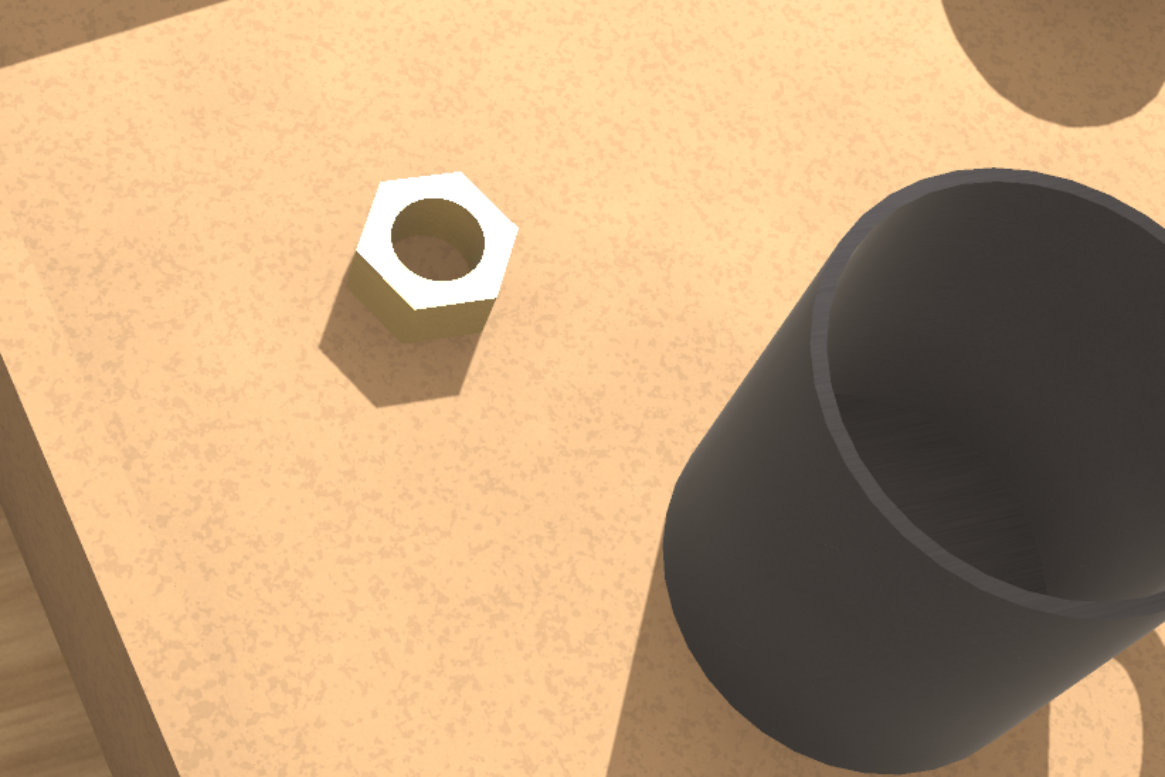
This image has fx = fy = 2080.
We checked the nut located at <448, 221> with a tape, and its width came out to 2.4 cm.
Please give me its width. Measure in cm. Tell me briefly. 2.4 centimeters wide.
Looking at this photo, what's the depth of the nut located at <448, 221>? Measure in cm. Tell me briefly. Depth: 35 centimeters.
